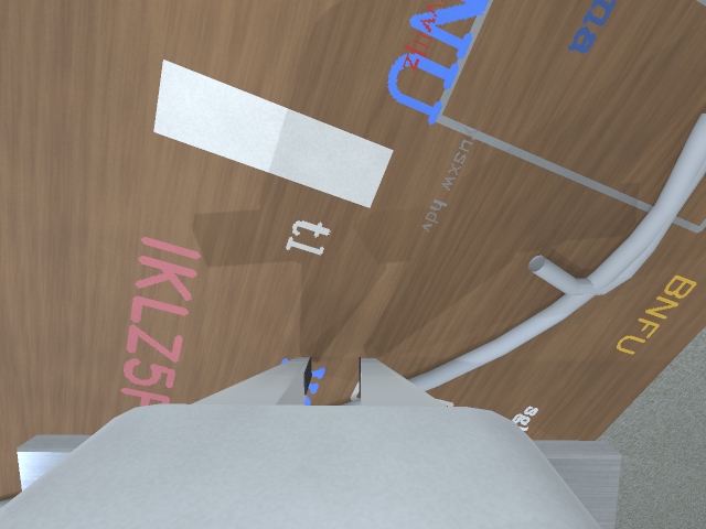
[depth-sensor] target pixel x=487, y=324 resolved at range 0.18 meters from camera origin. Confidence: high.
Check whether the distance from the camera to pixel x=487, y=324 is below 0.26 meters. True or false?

true

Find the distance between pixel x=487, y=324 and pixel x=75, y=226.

I get 0.19 meters.

